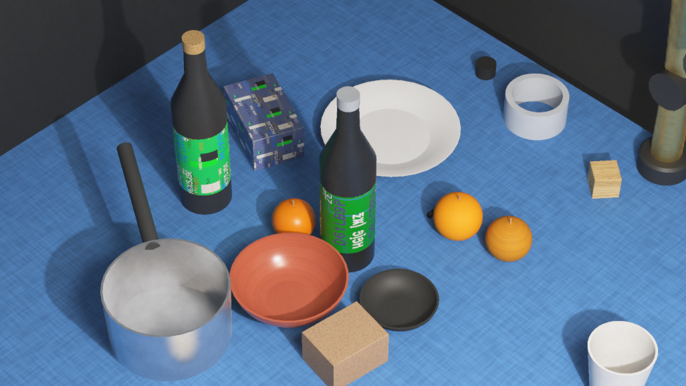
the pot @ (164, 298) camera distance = 231 cm
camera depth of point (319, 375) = 222 cm
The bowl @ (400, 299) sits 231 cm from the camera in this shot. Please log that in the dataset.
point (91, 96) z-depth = 259 cm
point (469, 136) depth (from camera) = 254 cm
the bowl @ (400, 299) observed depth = 231 cm
